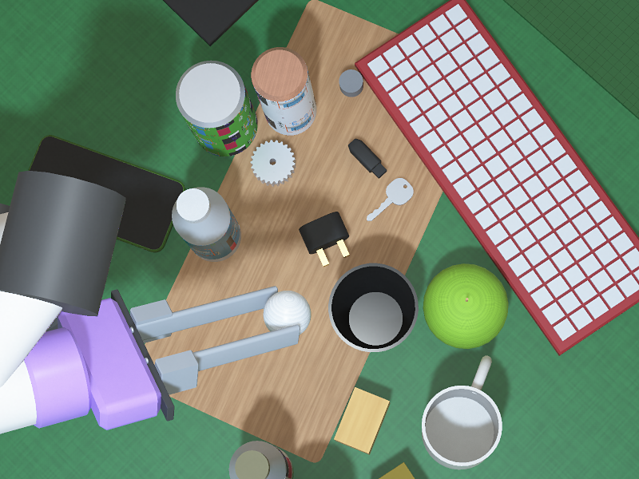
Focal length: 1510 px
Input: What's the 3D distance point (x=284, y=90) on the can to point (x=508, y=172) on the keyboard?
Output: 0.25 meters.
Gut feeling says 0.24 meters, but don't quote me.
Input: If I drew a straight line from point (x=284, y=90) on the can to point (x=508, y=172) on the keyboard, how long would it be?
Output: 0.25 meters.
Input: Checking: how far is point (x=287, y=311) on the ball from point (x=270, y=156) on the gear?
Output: 0.32 meters.
